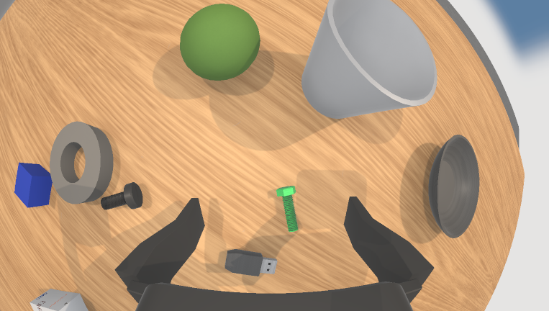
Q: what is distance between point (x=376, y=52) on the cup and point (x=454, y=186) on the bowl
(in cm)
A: Estimated: 20.5 centimeters.
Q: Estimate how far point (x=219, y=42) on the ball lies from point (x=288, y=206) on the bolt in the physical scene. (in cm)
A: Straight line: 11.8 centimeters.
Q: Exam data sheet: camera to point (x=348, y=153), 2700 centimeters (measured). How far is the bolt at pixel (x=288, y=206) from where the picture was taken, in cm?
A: Depth: 14.6 centimeters.
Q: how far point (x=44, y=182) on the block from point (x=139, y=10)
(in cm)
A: I'd say 19 centimeters.
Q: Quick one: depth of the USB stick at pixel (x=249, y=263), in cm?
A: About 13.6 centimeters.
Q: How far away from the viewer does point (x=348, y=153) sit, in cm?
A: I think there's been a mix-up: it looks like 17 centimeters, not 2700 centimeters.
